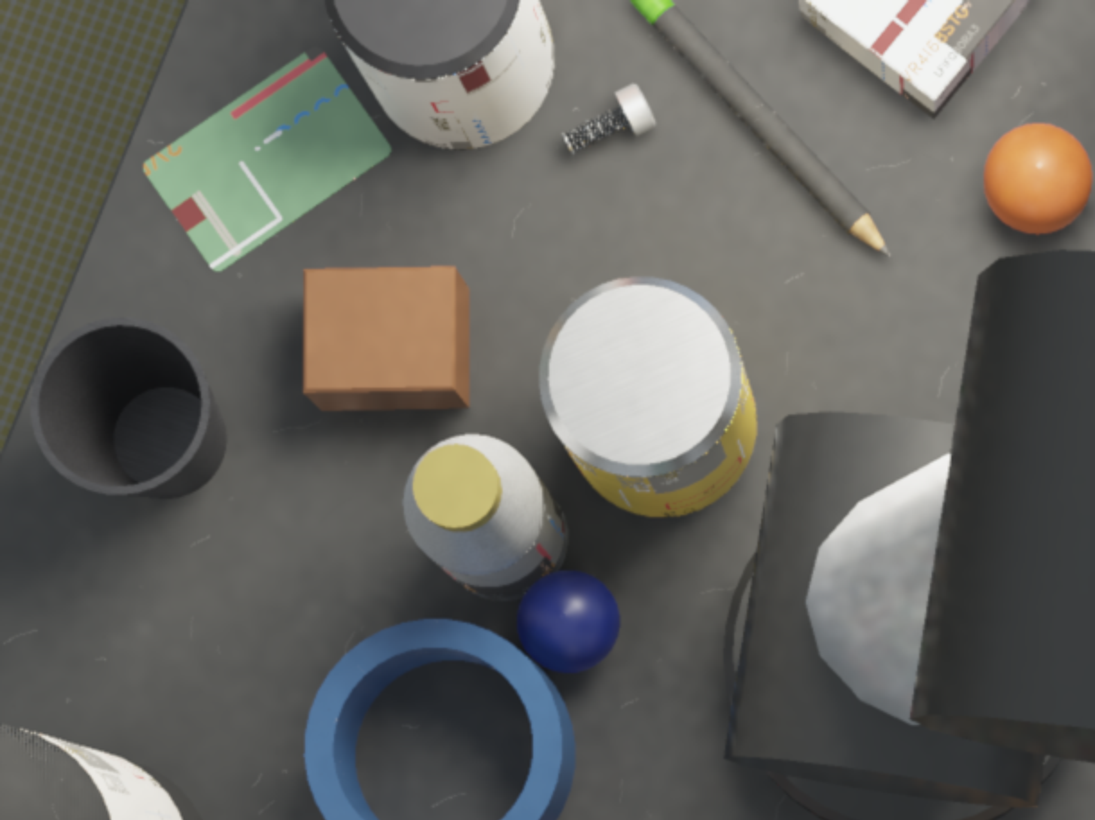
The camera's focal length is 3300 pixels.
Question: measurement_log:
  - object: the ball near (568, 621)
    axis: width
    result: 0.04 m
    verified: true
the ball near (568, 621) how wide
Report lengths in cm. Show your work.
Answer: True size = 4.0 cm (as stated)
So the width is 4.0 cm.
